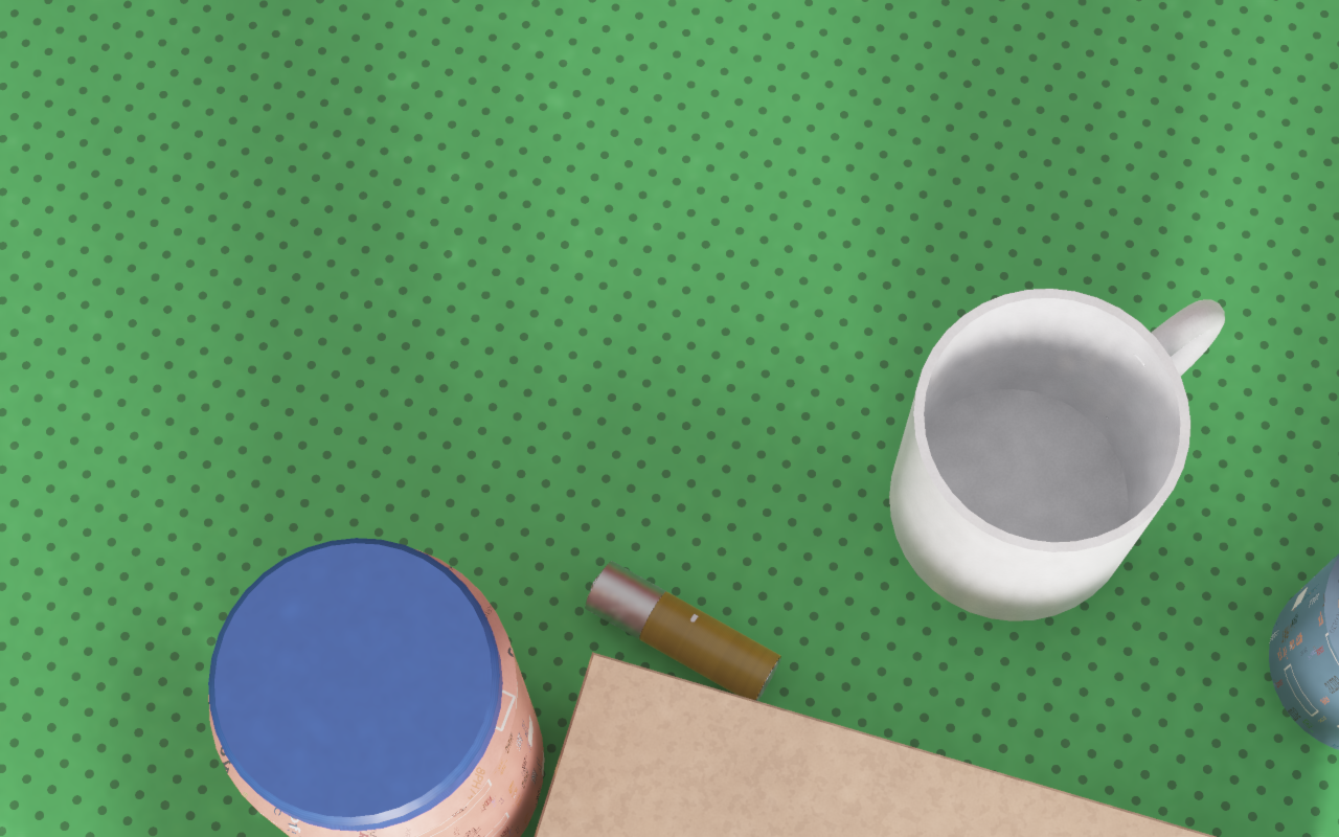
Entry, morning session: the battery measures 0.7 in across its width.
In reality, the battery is 0.7 in wide.
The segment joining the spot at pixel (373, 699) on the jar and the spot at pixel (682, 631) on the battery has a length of 6.5 in.
